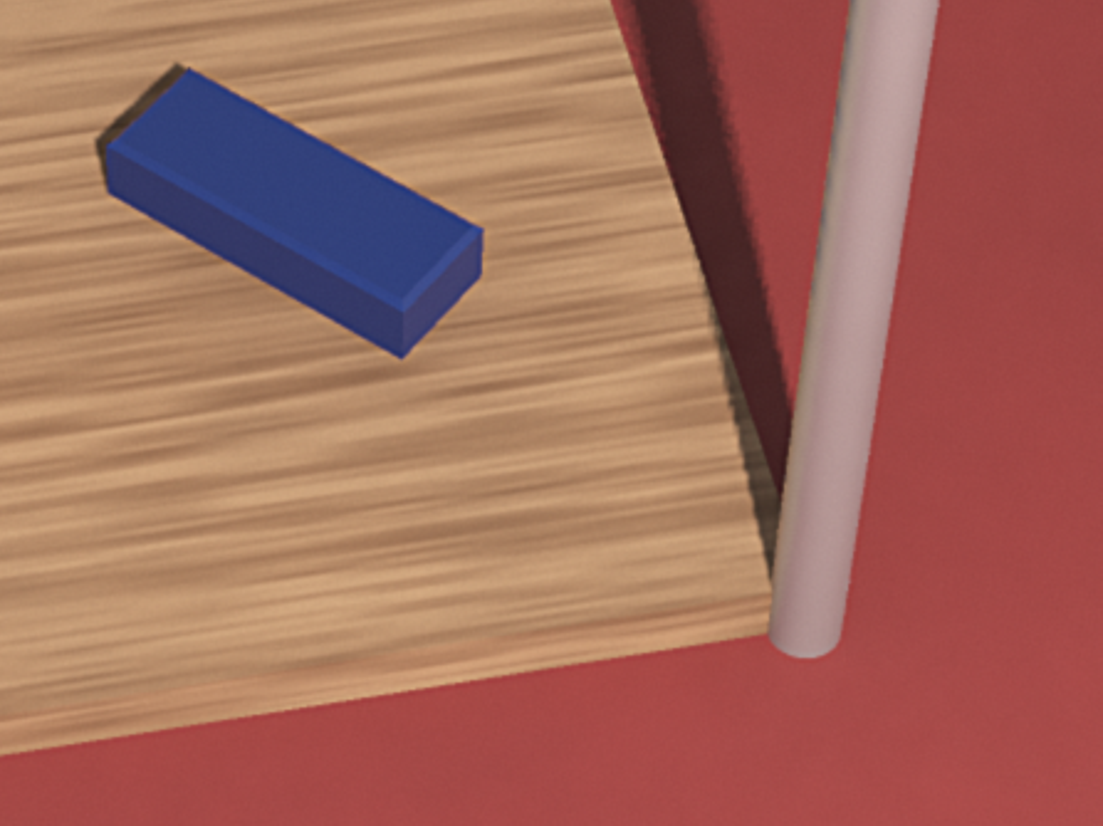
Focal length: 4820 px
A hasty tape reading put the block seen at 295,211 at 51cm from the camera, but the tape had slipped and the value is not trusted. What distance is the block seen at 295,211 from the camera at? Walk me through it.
Actual span ≈ 2.5 cm
Edge pixels: (257, 275), (330, 146)
Apparent span = √((330 − 257)² + (275 − 146)²) = 148 px
Distance from the camera = focal length × actual span / apparent span = 4820 × 2.5 / 148 = 81.4 cm
